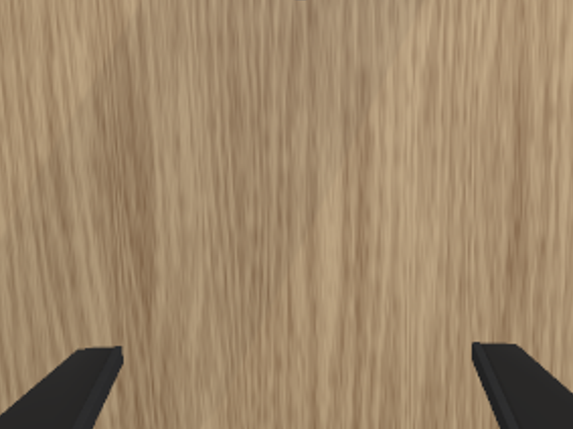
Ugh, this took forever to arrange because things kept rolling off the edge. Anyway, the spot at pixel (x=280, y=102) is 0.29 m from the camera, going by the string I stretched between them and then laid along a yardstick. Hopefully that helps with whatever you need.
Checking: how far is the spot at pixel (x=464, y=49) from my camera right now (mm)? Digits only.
282

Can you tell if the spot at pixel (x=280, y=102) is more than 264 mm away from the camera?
Yep.

